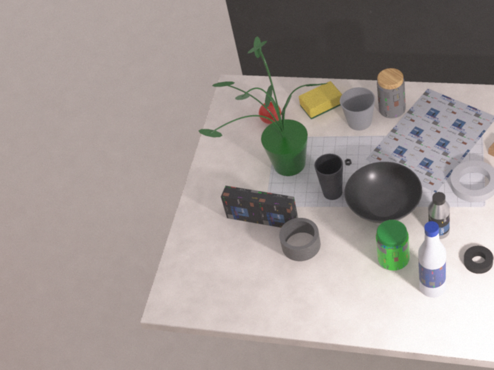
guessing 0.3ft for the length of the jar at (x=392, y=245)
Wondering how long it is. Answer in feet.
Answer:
0.4ft, roughly.
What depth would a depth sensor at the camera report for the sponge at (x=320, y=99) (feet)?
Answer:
The camera is 8.4ft from the sponge at (x=320, y=99).
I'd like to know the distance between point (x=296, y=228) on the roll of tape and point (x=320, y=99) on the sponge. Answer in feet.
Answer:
The distance is about 1.4ft.
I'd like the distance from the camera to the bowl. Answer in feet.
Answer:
About 7.8ft.
